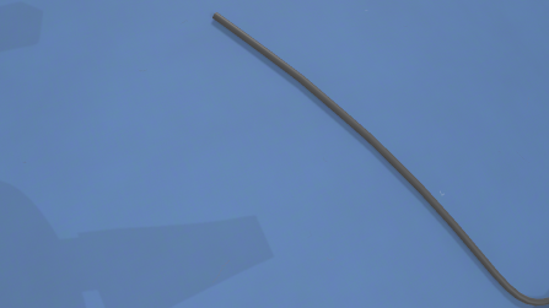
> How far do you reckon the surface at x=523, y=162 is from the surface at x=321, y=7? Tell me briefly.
I'd say 0.193 metres.
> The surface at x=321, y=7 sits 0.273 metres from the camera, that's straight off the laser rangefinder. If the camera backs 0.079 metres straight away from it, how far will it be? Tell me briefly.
That comes to 0.352 metres.
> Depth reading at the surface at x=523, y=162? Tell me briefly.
Depth: 0.26 metres.
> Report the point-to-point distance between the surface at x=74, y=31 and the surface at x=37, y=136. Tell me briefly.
It comes to 0.075 metres.
